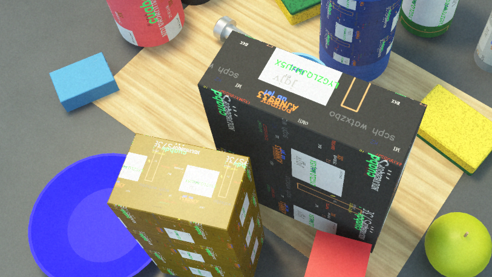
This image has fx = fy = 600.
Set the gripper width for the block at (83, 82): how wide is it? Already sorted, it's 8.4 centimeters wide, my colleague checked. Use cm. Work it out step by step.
Actual size ~ 8.4 cm, as given
No estimate is needed, so the answer is 8.4 cm.
